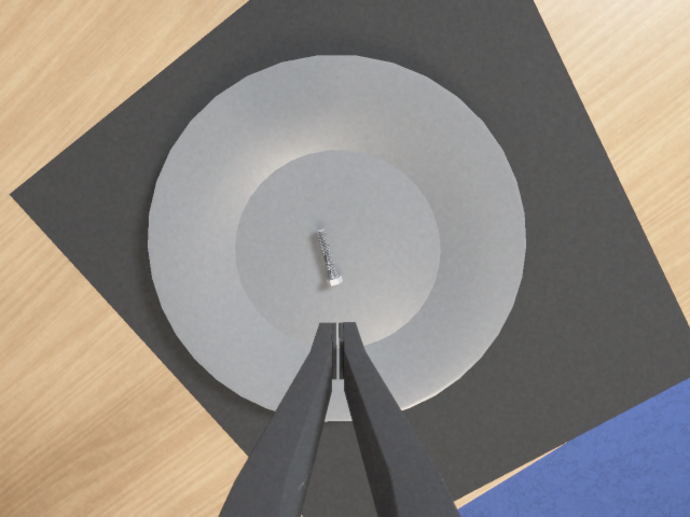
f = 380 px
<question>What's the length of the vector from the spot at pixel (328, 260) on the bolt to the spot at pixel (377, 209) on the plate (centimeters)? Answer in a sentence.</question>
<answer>A string stretched from the spot at pixel (328, 260) on the bolt to the spot at pixel (377, 209) on the plate would measure 4.8 cm.</answer>
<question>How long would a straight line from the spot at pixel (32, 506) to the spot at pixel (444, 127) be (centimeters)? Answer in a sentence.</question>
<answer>The straight-line distance between the spot at pixel (32, 506) and the spot at pixel (444, 127) is 44.8 cm.</answer>
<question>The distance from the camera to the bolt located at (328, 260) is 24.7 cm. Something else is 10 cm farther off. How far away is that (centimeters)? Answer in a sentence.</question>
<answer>That comes to 34.7 cm.</answer>
